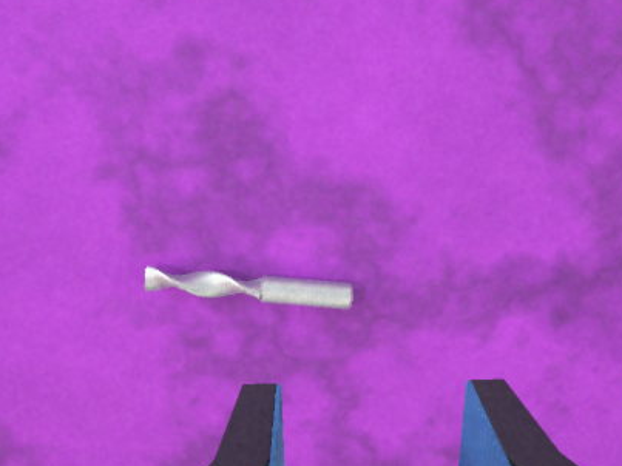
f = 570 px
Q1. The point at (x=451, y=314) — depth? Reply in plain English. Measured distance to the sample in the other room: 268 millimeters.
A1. The depth is 232 millimeters.

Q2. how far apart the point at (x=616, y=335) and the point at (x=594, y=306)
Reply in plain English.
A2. They're about 18 millimeters apart.

